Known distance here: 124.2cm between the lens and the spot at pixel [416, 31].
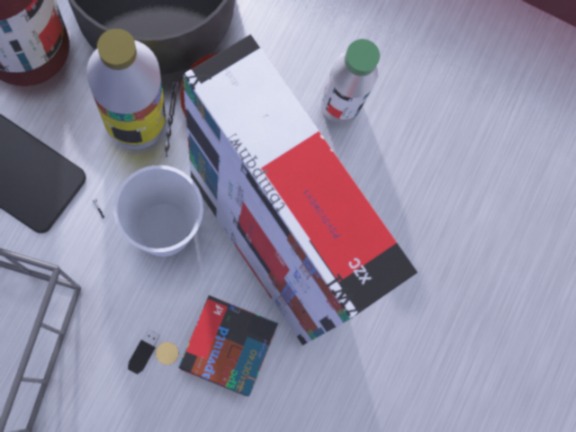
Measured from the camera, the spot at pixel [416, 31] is 124.2cm away.
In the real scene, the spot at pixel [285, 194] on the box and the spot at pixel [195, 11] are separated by 52.4cm, point to point.
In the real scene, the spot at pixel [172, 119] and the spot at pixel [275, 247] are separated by 36.3cm, point to point.
